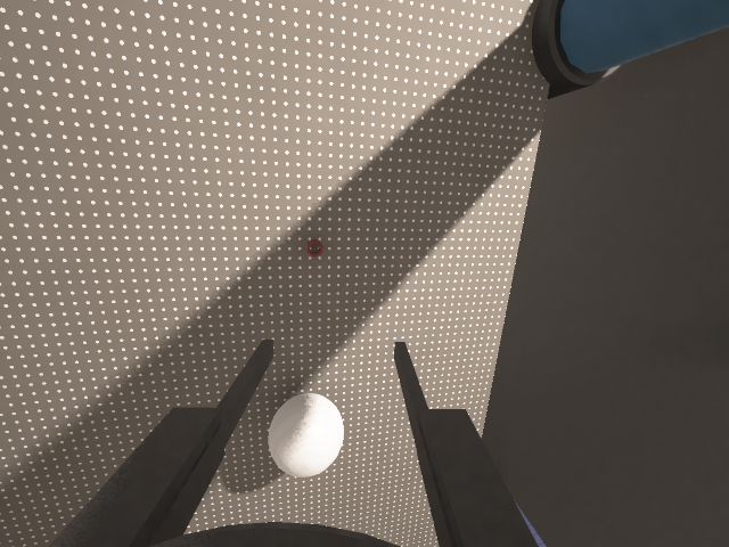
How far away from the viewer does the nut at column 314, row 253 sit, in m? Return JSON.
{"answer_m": 0.253}
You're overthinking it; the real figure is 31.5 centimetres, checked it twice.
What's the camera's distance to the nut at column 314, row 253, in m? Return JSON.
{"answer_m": 0.315}
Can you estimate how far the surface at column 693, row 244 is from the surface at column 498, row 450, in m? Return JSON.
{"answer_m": 1.907}
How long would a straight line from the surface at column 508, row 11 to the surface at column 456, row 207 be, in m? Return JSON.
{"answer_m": 0.195}
